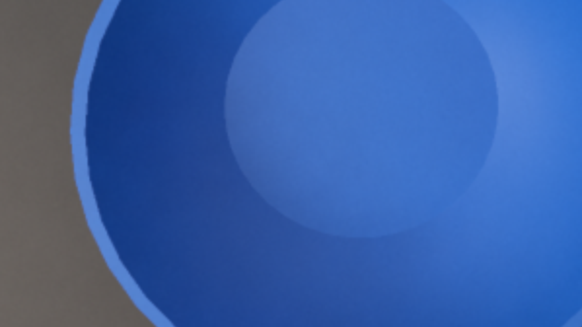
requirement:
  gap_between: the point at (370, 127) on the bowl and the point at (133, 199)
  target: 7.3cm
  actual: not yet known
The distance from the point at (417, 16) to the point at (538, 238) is 5.5cm.
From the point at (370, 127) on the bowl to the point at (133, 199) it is 5.6cm.
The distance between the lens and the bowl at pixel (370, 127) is 21.6cm.
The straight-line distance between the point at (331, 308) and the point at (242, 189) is 3.5cm.
